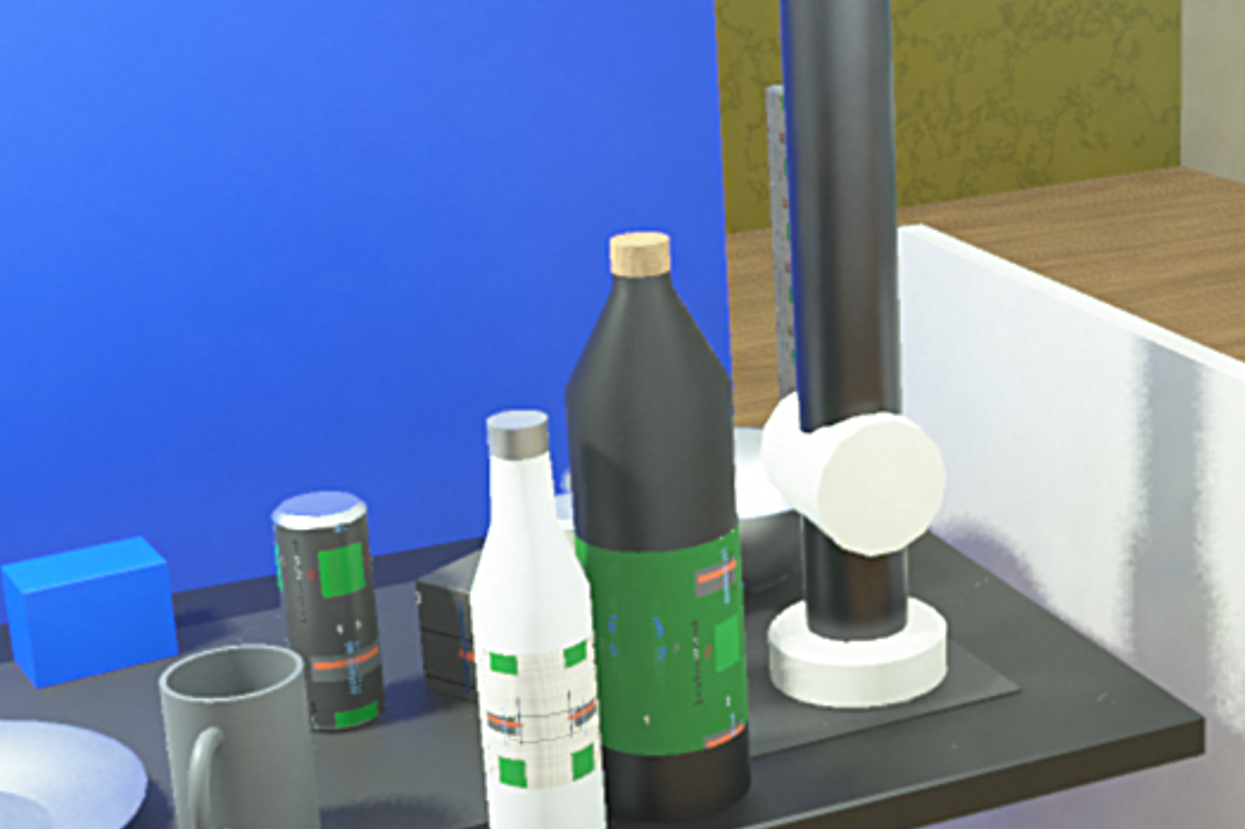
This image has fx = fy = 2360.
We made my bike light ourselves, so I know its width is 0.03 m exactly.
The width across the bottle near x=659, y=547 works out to 0.09 m.
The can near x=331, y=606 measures 0.05 m across.
